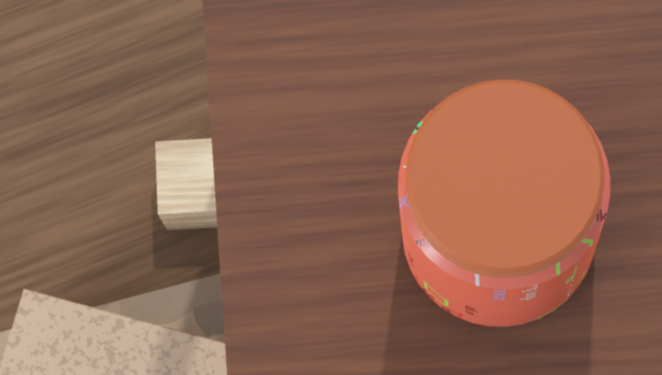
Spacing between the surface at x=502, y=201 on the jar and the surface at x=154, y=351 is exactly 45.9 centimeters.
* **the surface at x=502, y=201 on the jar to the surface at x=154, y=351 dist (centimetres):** 45.9
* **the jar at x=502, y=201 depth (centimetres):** 85.2
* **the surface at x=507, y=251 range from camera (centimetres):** 84.8
